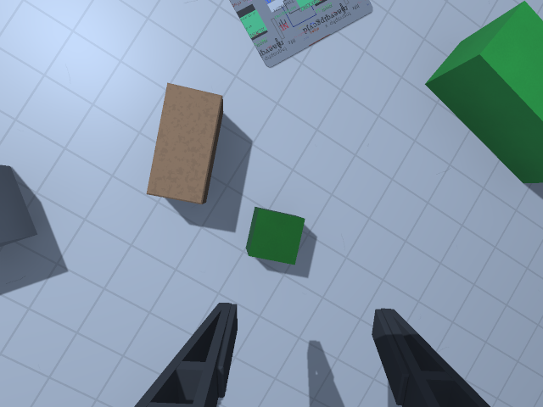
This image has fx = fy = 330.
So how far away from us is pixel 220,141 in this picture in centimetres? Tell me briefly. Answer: Somewhere near 21.8 centimeters.
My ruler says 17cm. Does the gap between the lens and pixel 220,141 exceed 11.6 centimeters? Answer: Yes.
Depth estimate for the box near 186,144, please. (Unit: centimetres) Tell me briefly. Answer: It's 13.8 centimeters away.
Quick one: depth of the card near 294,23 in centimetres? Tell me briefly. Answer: The depth is 17.2 centimeters.
